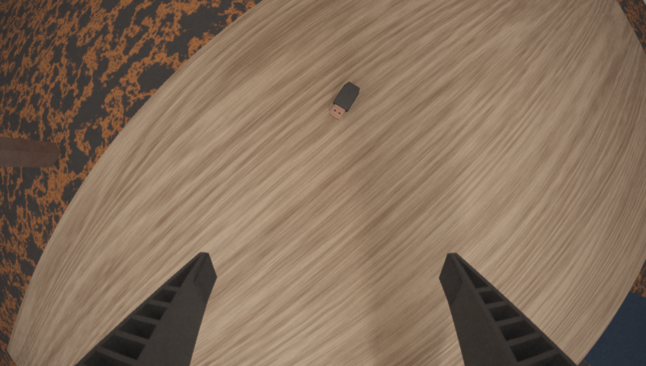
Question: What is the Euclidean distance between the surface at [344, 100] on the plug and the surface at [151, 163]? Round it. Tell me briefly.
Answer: ~9 in

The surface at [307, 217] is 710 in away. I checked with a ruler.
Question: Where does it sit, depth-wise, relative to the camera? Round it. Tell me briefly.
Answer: 710 in can't be right. It looks like about 11 in.

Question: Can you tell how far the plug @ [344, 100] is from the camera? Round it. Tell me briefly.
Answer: About 10 in.

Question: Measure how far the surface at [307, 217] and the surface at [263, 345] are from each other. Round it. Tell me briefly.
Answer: Somewhere around 6 in.

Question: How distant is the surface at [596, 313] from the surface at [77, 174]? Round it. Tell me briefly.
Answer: I'd say 78 in.

